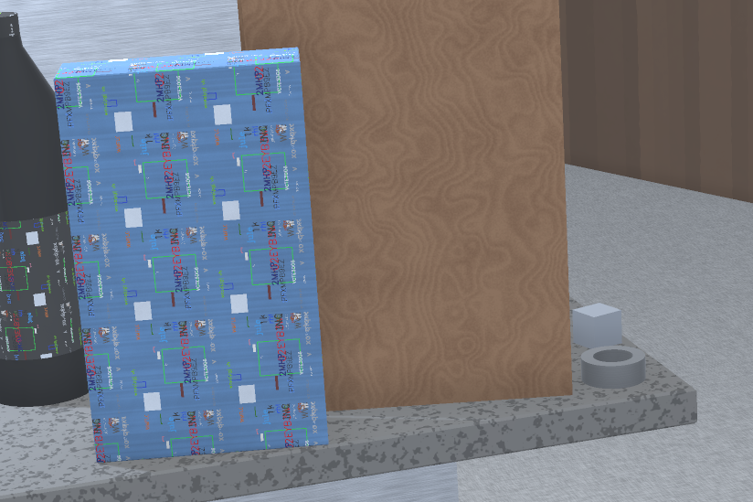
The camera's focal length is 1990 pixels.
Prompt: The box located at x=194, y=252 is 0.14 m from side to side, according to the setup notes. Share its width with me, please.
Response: 0.14 m

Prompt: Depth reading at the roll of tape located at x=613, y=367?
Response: The camera is 1.27 m from the roll of tape located at x=613, y=367.

